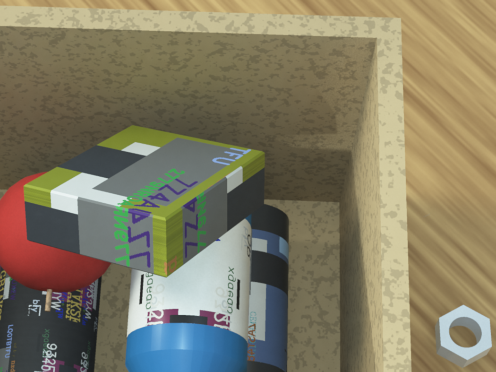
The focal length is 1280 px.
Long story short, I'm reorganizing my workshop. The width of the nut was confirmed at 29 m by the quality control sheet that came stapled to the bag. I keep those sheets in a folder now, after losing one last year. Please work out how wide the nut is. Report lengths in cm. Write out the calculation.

29 m can't be right, so I'll go by the picture.
Depth ≈ 65.1 cm
Edge pixels: (436, 322), (489, 350)
Apparent span = √((489 - 436)² + (350 - 322)²) = 60 px
Physical span = depth · apparent span / focal length = 65.1 · 60 / 1280 = 3.1 cm
